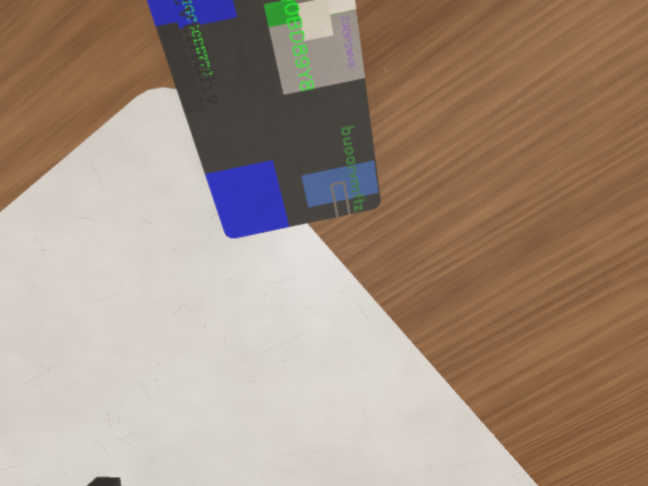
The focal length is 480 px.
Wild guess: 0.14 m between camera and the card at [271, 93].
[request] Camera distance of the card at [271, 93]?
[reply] 0.142 m
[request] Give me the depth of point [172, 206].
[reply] 0.157 m
